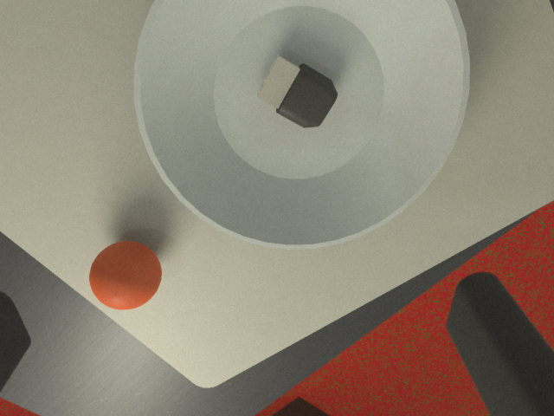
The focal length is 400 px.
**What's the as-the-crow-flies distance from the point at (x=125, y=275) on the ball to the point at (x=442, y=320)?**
Looks like 1.099 metres.

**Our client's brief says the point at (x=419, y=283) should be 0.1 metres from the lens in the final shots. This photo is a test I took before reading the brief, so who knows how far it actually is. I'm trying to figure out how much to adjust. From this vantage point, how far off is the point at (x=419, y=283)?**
Estimated at 0.272 metres.

